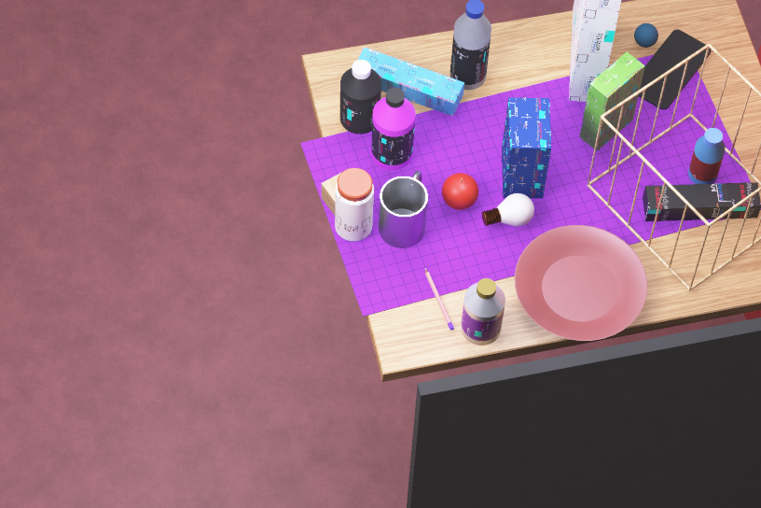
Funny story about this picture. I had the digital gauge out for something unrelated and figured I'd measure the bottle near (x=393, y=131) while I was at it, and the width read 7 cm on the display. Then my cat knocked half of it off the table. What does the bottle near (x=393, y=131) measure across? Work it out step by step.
Actual size = 7.0 cm (your figure)
So the width is 7.0 cm.
